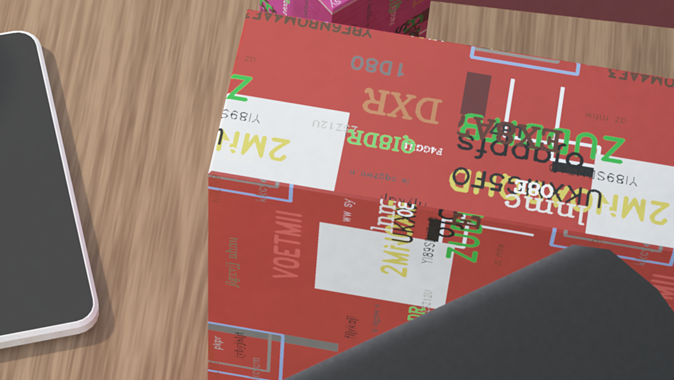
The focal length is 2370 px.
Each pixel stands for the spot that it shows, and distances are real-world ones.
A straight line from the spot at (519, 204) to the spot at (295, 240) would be 0.073 meters long.
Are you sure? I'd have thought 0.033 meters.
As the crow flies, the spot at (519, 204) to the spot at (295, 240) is 0.073 meters.
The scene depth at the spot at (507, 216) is 0.71 meters.
